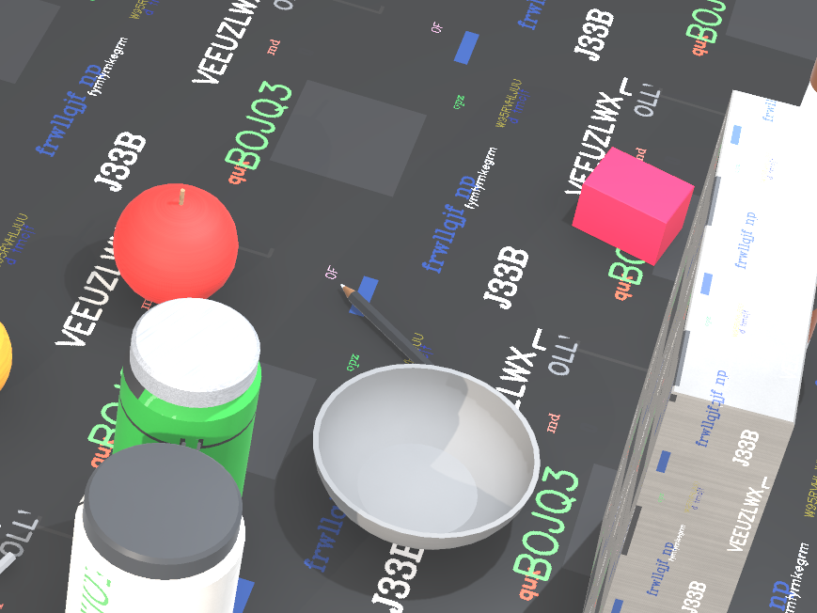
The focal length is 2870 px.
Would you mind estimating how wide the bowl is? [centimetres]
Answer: 11.8
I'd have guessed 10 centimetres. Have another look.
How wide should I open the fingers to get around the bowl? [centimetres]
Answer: 11.8
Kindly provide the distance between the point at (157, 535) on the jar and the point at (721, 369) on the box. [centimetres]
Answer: 28.4
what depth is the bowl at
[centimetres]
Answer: 152.9
